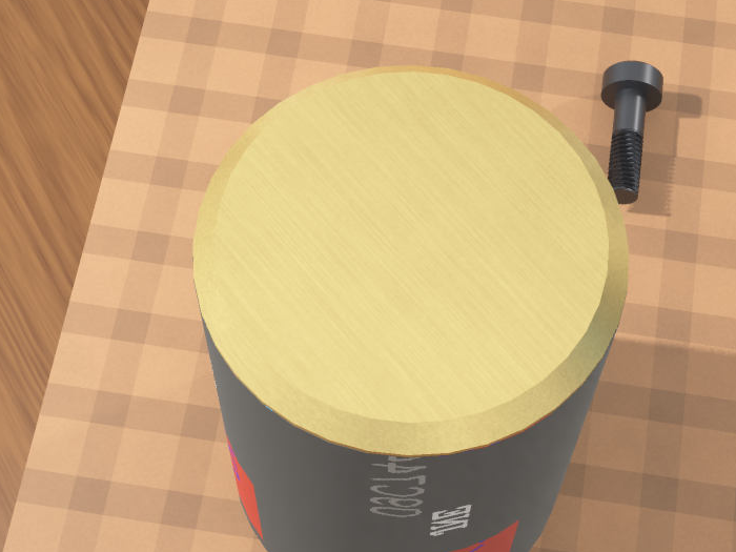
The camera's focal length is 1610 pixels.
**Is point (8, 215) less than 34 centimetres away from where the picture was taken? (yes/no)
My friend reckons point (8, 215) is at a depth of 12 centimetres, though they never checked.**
No

